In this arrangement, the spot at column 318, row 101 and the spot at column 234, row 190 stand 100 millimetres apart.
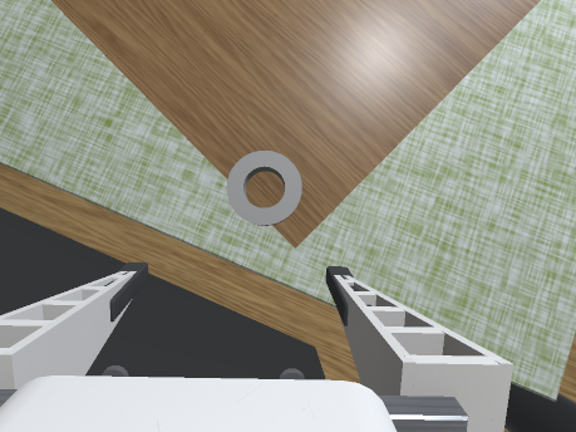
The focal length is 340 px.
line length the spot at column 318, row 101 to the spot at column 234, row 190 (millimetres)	100
